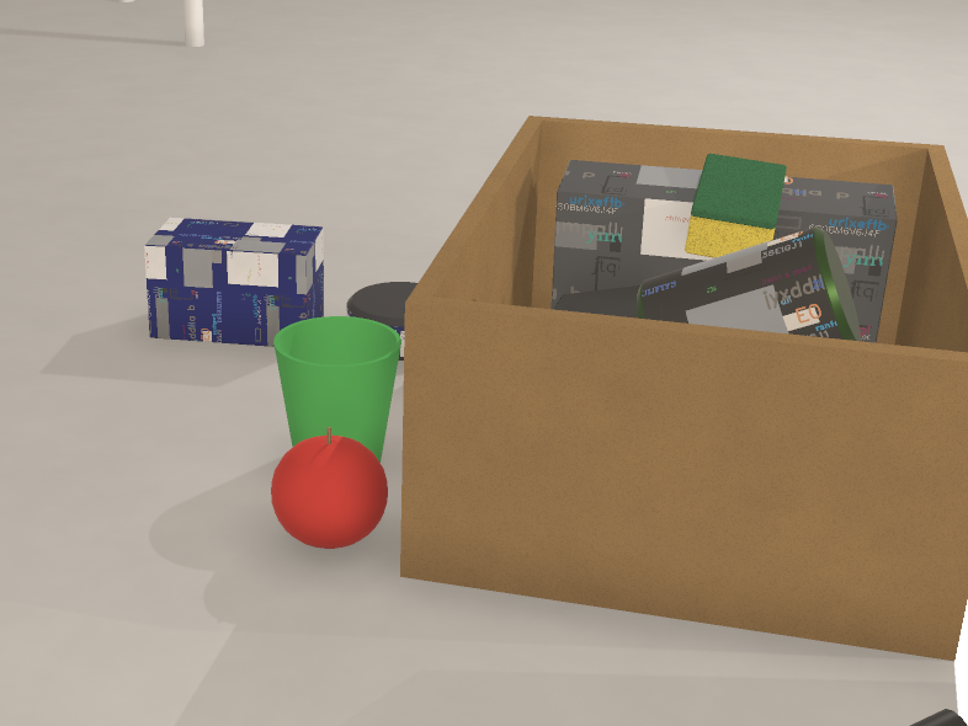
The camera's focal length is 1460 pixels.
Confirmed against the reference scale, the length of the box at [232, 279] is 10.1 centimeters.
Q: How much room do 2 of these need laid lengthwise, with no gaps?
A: 20.2 centimeters
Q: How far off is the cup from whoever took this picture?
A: 66.9 centimeters
